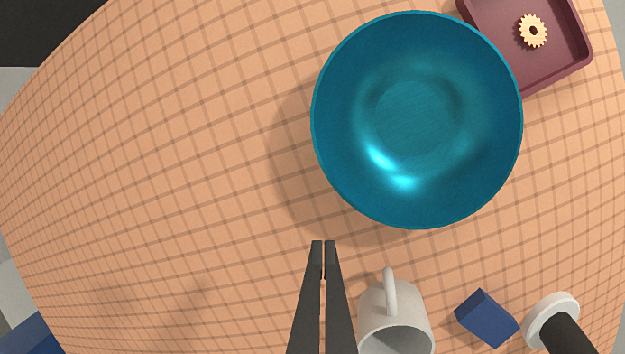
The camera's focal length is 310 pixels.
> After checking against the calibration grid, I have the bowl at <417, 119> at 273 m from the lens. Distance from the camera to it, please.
It looks closer to 273 mm, so I'd double-check that 273 m.
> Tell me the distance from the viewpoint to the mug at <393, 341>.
Roughly 308 mm from the viewpoint.
